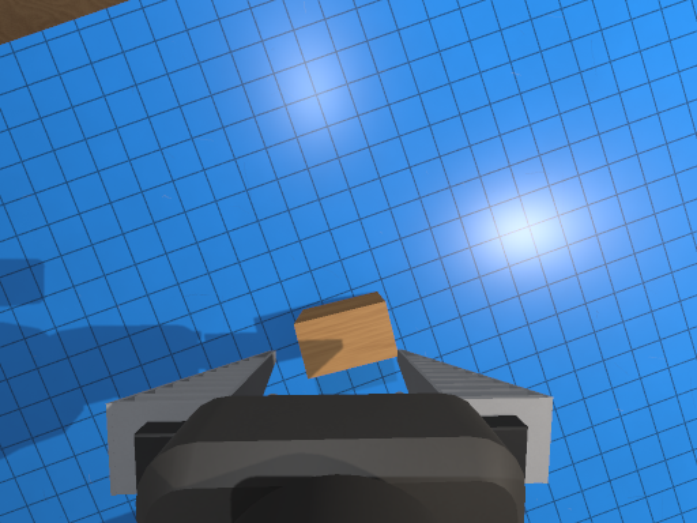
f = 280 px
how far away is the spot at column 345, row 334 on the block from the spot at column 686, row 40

35.3 cm

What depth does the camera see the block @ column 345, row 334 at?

17.9 cm

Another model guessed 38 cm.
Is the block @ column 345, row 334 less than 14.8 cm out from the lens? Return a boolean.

False

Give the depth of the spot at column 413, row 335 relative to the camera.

22.4 cm

